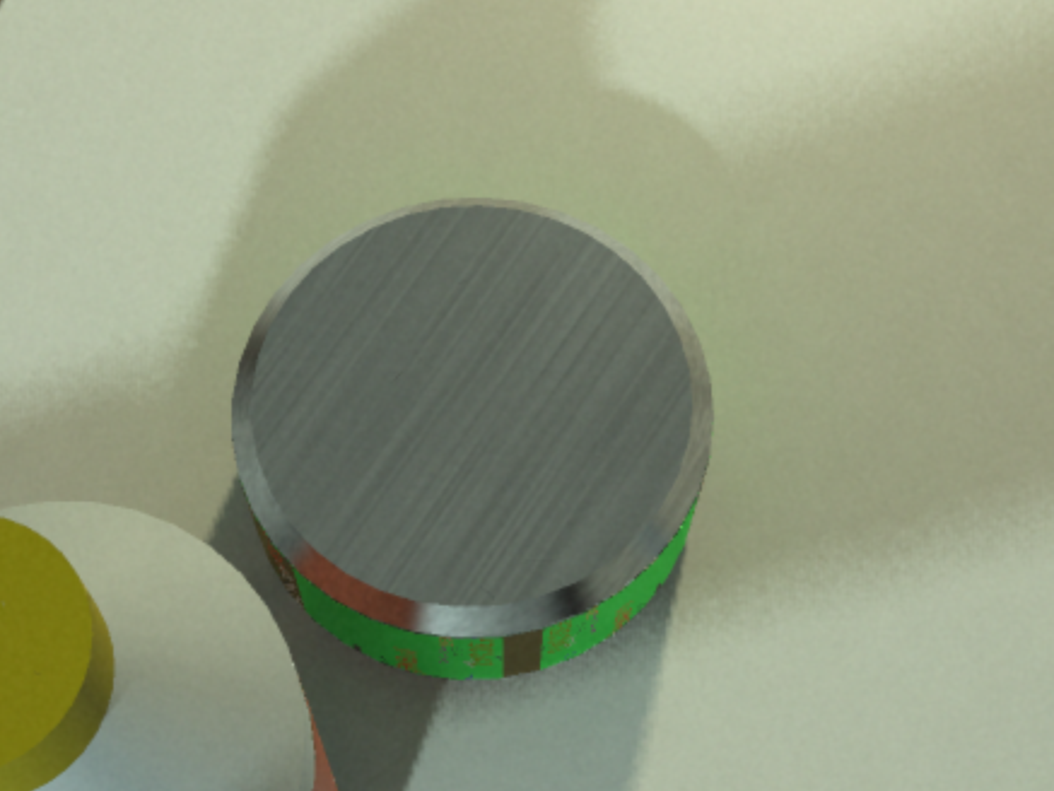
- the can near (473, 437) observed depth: 0.33 m
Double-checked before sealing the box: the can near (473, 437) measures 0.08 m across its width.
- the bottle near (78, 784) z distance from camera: 0.21 m
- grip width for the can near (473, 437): 0.08 m
